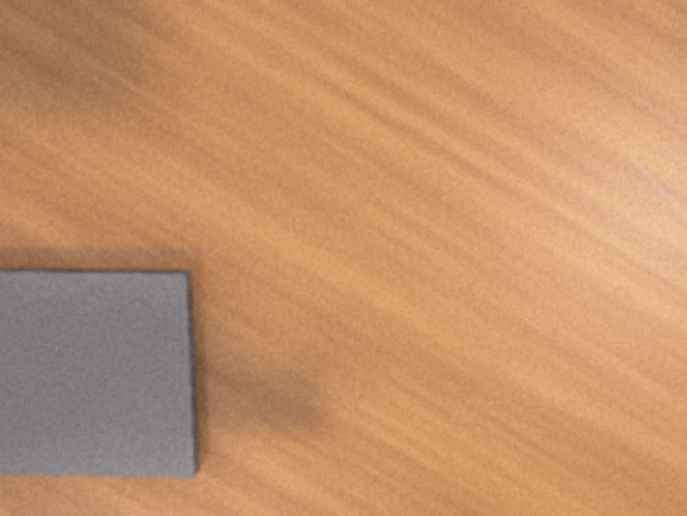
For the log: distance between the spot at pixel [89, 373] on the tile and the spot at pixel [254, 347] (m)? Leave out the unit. 0.042
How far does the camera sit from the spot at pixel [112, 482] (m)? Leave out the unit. 0.211
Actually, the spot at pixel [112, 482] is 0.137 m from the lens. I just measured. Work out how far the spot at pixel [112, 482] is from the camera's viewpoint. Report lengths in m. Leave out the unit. 0.137
